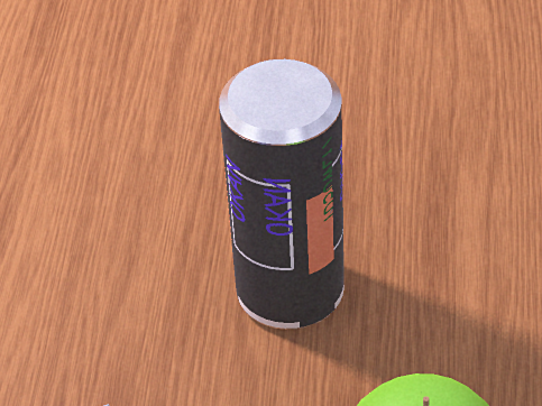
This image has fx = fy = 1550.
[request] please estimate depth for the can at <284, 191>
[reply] 674 millimetres
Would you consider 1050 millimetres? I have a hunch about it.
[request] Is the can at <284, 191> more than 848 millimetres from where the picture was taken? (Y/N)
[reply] N
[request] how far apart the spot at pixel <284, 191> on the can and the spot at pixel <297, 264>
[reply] 50 millimetres
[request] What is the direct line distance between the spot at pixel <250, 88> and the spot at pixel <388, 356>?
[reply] 153 millimetres
